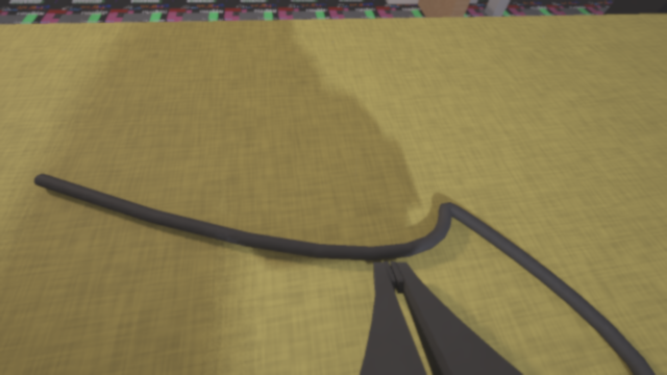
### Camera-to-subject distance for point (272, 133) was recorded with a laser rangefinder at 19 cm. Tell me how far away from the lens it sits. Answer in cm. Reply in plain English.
It's 19 centimeters, as stated.

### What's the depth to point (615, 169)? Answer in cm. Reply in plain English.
That's 19.3 centimeters.

